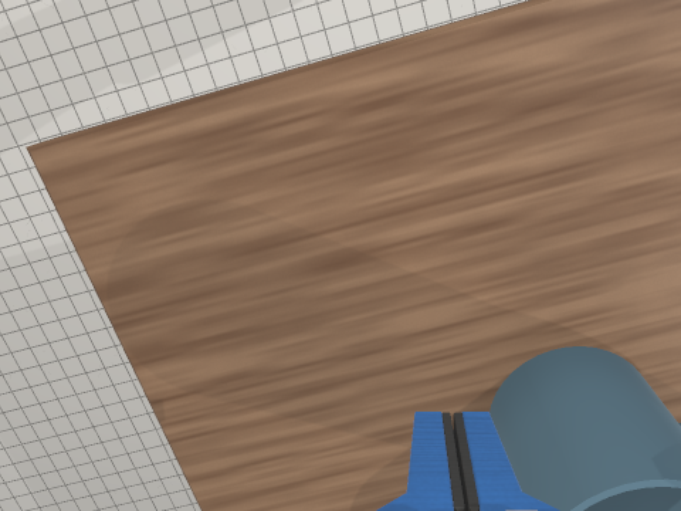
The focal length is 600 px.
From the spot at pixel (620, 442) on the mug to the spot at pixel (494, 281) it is 8.3cm.
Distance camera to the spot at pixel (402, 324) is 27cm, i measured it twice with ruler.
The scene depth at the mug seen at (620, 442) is 20.5cm.
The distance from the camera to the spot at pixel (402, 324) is 27cm.
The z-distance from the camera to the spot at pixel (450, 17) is 98.8cm.
